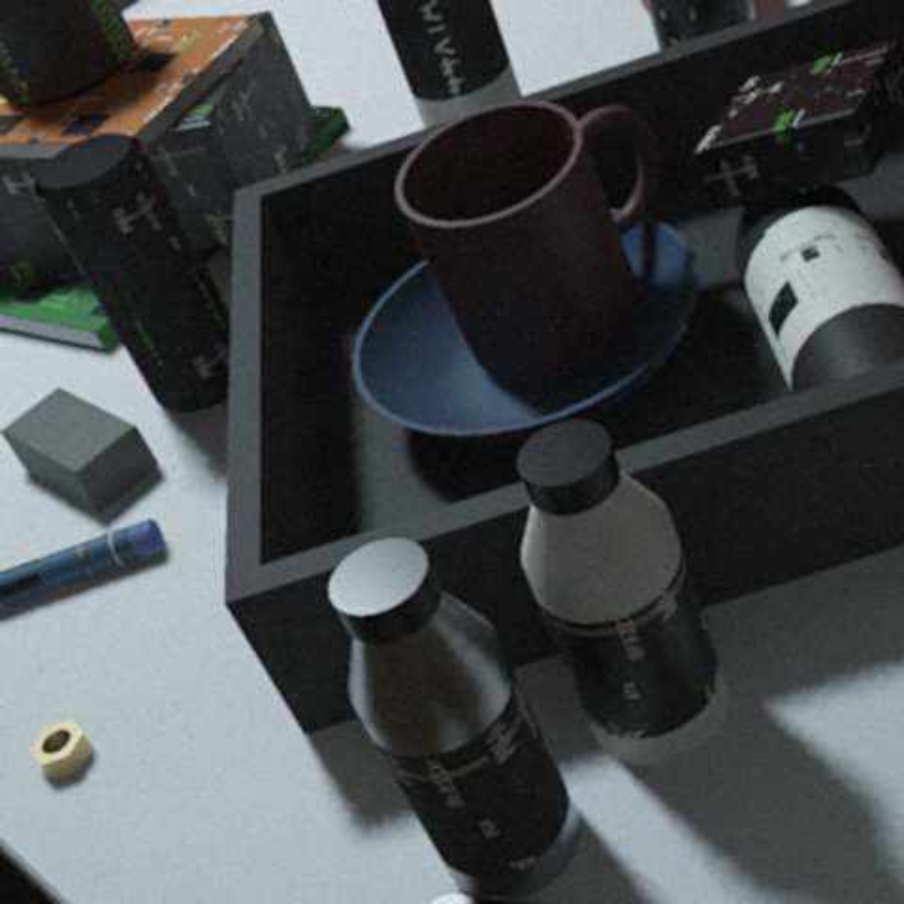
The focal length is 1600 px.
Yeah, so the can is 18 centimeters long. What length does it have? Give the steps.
True span ≈ 18.0 cm (from the question)
Answer: 18.0 cm
